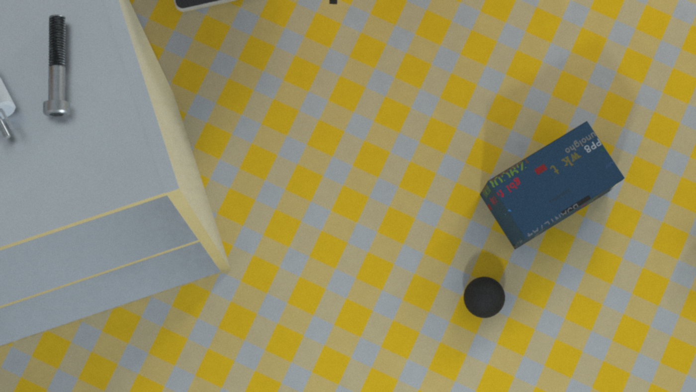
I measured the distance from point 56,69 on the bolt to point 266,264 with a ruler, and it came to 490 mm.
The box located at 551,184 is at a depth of 1272 mm.
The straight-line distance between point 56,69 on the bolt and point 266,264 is 490 mm.
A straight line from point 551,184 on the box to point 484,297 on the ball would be 133 mm long.
